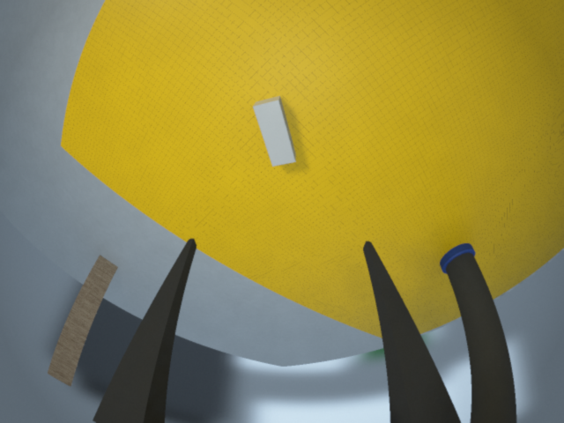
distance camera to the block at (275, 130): 22.6 cm.
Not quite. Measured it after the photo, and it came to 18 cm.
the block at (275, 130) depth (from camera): 18 cm.
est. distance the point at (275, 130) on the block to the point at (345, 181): 9.6 cm.
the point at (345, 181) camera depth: 23 cm.
